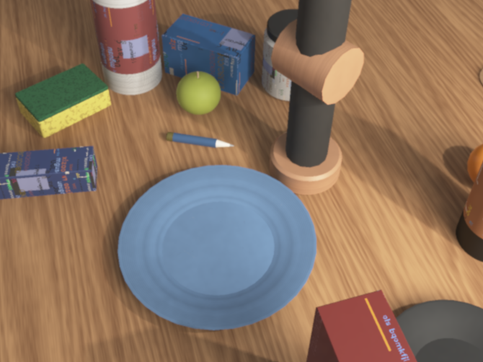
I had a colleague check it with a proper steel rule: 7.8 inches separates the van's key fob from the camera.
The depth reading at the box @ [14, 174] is 30.8 inches.
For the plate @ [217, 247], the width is 9.1 inches.
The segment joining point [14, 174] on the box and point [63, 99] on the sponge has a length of 5.7 inches.
